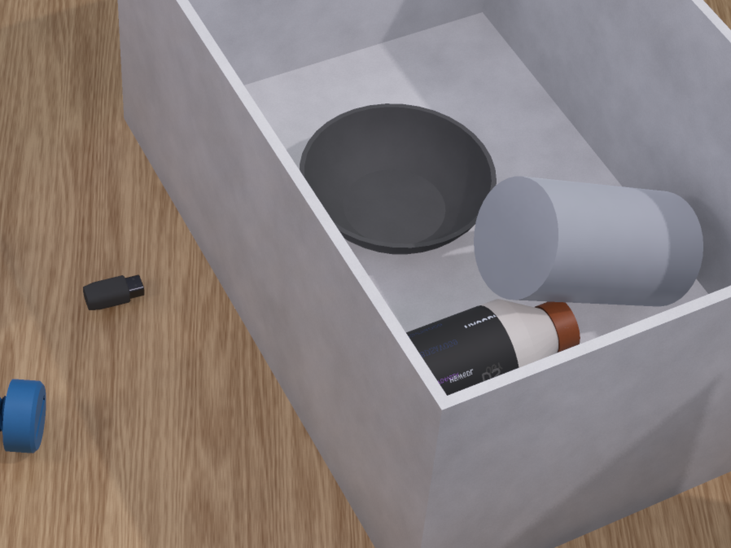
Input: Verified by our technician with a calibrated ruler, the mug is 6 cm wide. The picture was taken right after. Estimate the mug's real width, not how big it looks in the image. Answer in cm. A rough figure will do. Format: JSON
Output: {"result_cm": 6}
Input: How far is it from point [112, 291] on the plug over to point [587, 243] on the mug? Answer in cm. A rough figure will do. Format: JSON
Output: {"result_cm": 25}
